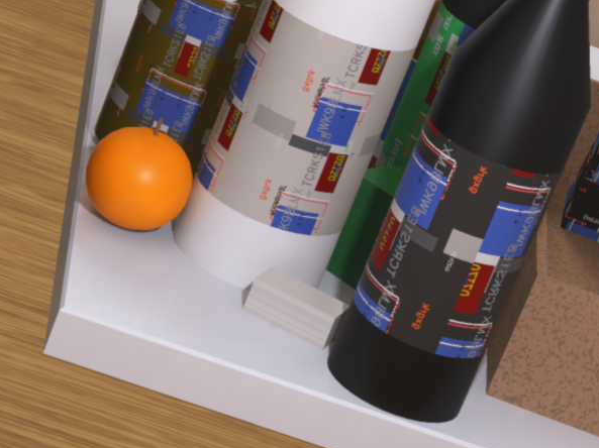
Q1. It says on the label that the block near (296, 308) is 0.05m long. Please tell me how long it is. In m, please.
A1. 0.05m.

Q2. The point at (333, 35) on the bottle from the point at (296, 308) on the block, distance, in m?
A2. 0.14m.

